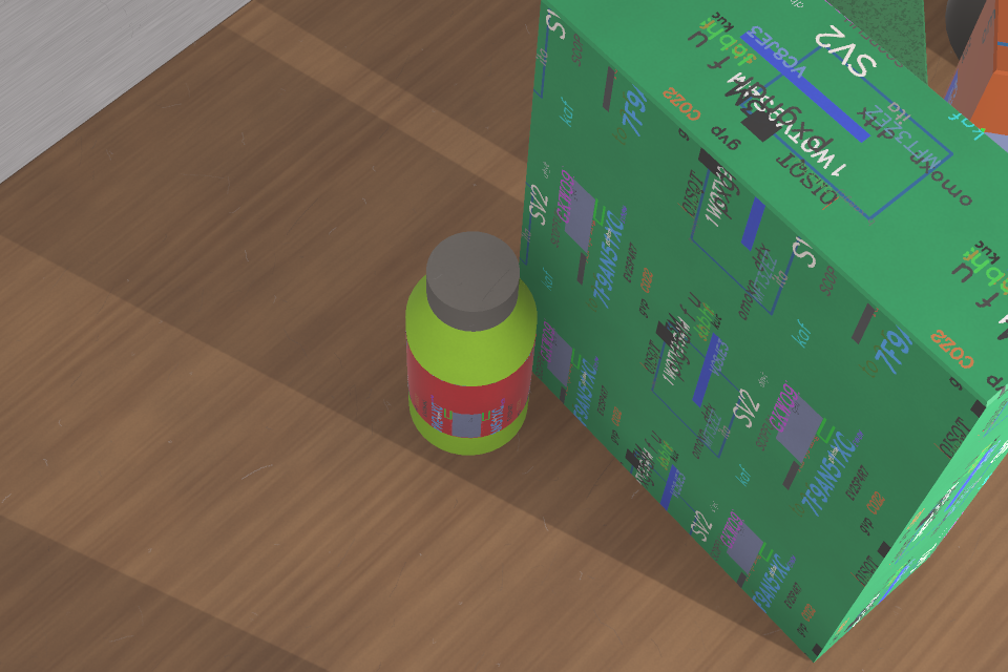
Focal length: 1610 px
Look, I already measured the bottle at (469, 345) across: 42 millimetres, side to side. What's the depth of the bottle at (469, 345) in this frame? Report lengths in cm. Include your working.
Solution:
True size ≈ 4.2 cm, as given
Edges: (407, 338), (533, 348)
Size in the image = sqrt((533 - 407)^2 + (348 - 338)^2) = 126 px
Depth = focal length * true size / size in the image = 1610 * 4.2 / 126 = 53.7 cm
